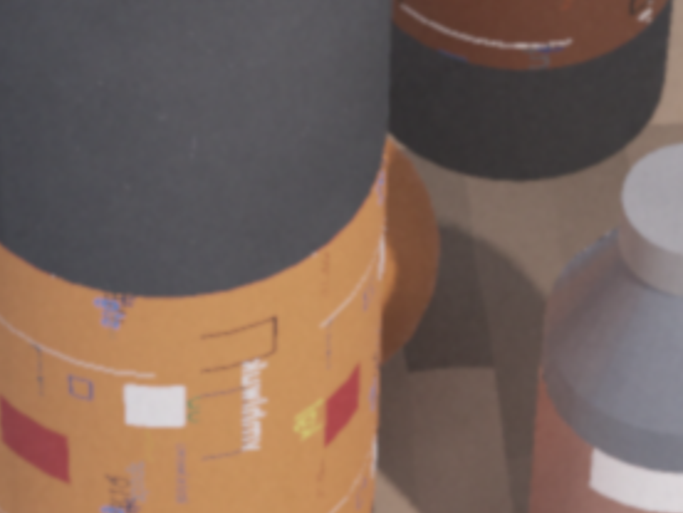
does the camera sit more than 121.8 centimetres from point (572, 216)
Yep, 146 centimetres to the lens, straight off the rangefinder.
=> yes
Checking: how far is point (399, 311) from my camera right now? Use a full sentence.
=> The camera sees point (399, 311) at a depth of 137.4 centimetres.
